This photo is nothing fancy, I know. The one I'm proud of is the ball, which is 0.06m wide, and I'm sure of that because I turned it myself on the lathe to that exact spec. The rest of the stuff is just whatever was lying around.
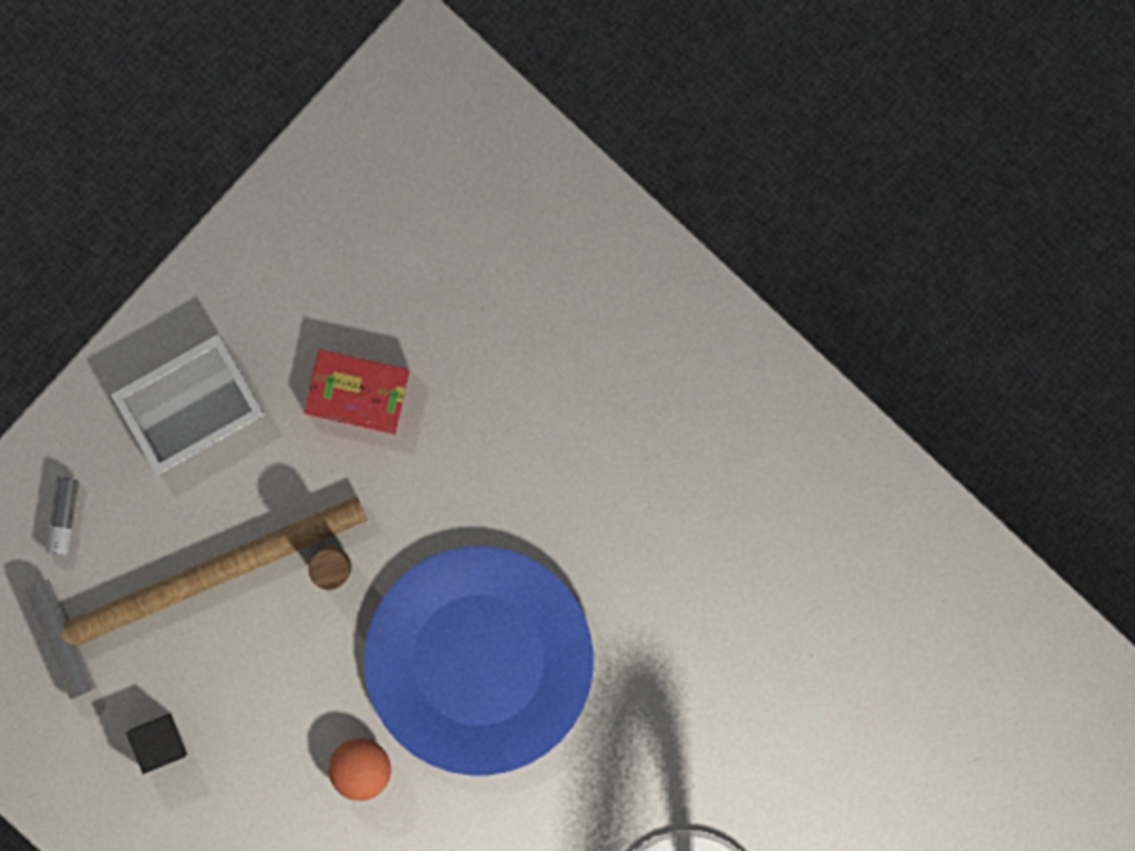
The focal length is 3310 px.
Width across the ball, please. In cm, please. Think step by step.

Actual size ≈ 6.0 cm (from the question)
No estimate is needed, so the answer is 6.0 cm.
